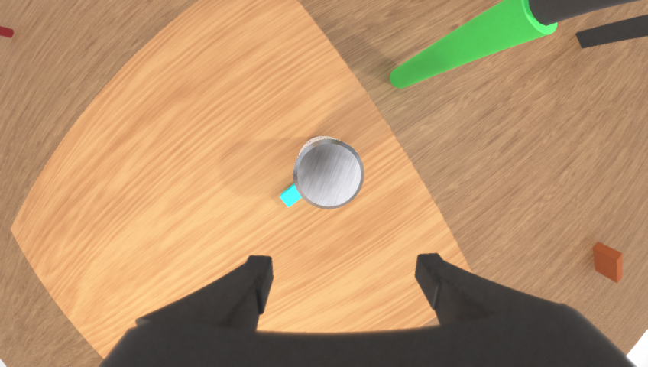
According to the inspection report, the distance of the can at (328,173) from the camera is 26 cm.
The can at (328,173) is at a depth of 26 cm.
